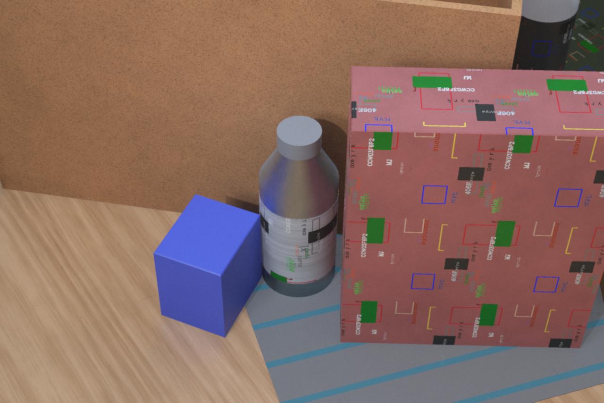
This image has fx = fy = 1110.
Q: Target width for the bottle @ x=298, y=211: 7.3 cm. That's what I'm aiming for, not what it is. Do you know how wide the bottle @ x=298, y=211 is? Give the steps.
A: Distance from the camera ≈ 76.7 cm
Edge pixels: (259, 206), (337, 206)
Apparent size = 337 - 259 = 78 px
Real size = distance from the camera · apparent size / focal length = 76.7 · 78 / 1110 = 5.4 cm
